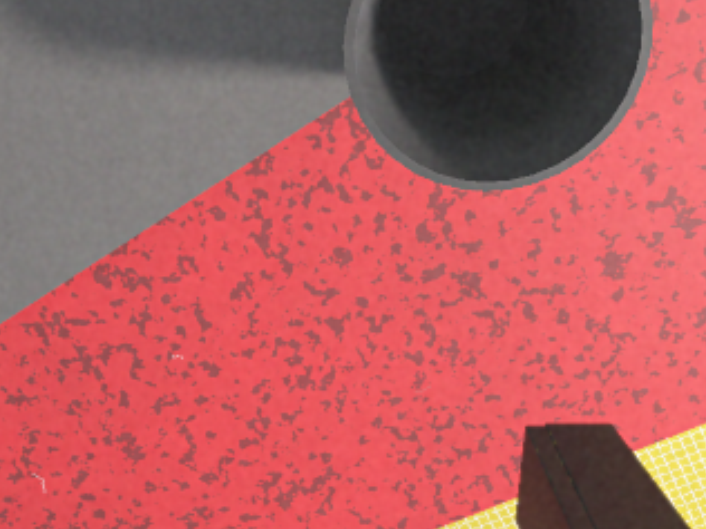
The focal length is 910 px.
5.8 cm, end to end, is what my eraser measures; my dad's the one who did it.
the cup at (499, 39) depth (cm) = 34.8
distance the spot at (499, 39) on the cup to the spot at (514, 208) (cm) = 7.3
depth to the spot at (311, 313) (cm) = 40
